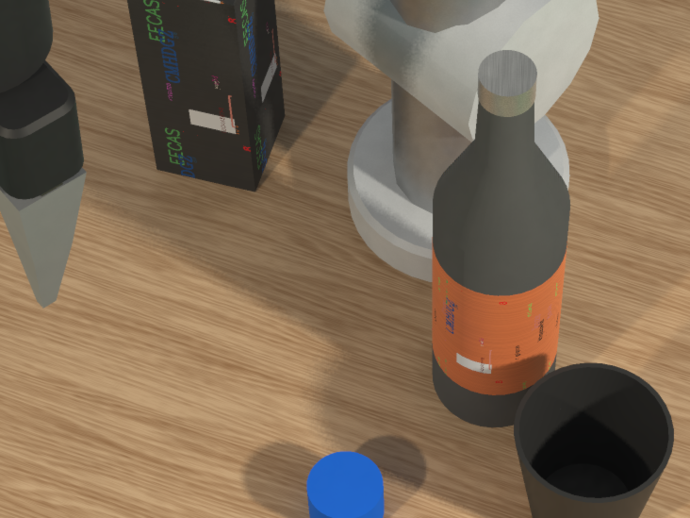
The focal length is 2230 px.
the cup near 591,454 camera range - 133.6 cm
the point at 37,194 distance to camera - 99.4 cm
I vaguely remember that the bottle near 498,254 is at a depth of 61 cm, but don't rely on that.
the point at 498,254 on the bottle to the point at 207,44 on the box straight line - 25.1 cm
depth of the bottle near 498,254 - 120.7 cm
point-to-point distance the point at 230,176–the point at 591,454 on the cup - 30.7 cm
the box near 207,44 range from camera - 134.8 cm
